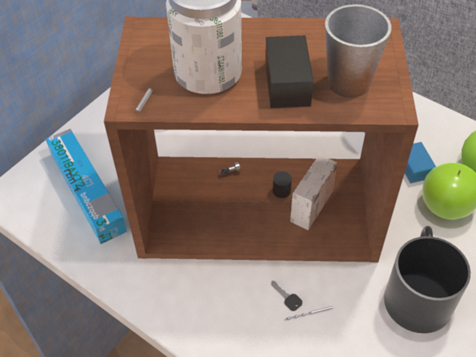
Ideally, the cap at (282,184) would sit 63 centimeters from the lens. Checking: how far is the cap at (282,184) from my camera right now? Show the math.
True size ≈ 2.6 cm
Edges: (273, 184), (291, 185)
Size in the image = √((291 − 273)² + (185 − 184)²) = 18 px
Focal length ≈ 670 px
Distance = focal length × true size / size in the image = 670 × 2.6 / 18 = 96.8 cm
